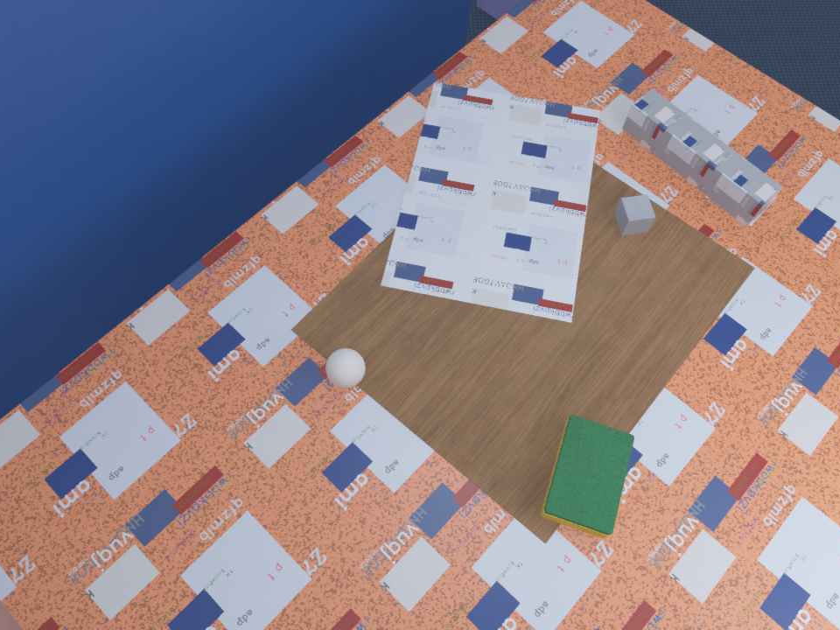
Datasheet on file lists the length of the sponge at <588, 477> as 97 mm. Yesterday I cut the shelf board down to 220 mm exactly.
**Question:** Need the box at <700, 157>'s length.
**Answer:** 183 mm.

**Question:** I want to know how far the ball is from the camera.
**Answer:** 698 mm.

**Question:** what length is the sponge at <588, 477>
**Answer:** 97 mm.

